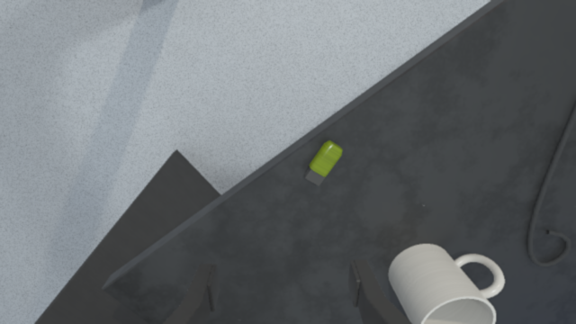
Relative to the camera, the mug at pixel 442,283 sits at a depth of 14 in.
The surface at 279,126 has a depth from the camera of 44.9 in.
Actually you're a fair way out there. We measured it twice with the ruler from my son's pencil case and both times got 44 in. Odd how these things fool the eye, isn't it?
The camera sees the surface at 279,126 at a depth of 44 in.
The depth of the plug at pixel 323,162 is 13.4 in.
